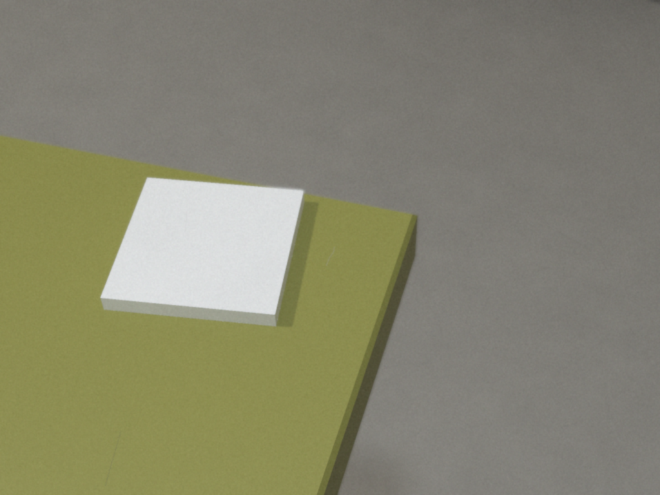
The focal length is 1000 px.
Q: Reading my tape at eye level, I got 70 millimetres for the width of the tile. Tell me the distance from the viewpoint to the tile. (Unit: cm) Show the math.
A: True span: about 7.0 cm (as stated)
Opposite edges: (123, 242), (291, 258)
Span in pixels = sqrt((291 - 123)^2 + (258 - 242)^2) = 169 px
Distance = focal length * true span / span in pixels = 1000 * 7.0 / 169 = 41.4 cm
